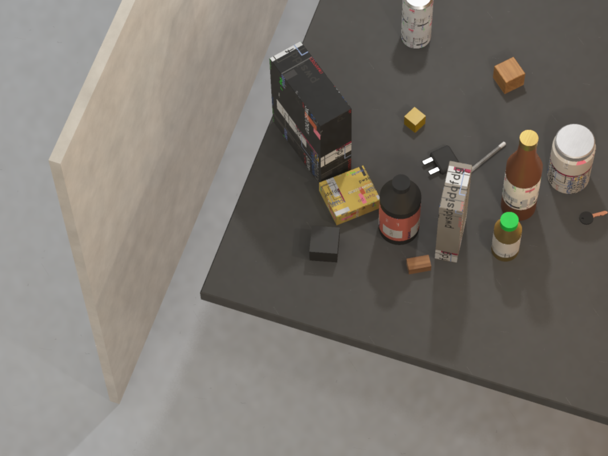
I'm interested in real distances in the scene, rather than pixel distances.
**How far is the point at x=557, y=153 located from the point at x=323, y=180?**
1.3 ft

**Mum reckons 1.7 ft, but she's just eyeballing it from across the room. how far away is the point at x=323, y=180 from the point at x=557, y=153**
1.3 ft

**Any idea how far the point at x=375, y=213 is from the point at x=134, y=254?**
1.7 ft

